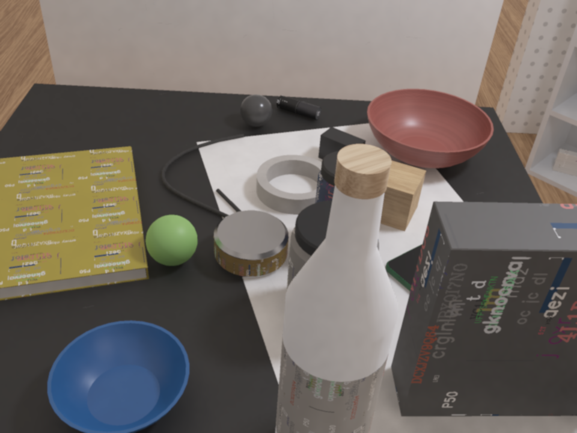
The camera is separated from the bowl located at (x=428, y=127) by 948 millimetres.
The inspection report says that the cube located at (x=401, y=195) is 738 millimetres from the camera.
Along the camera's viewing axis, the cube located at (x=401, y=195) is 738 millimetres out.
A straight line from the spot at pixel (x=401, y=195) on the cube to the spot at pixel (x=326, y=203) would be 166 millimetres long.
